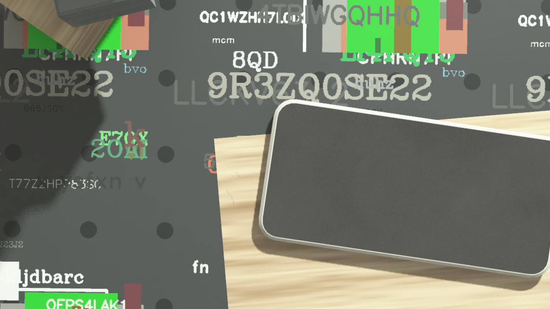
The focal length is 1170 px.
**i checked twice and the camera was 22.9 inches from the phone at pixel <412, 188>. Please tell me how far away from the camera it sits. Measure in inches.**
22.9 inches

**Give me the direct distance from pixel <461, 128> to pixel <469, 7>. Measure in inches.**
2.4 inches

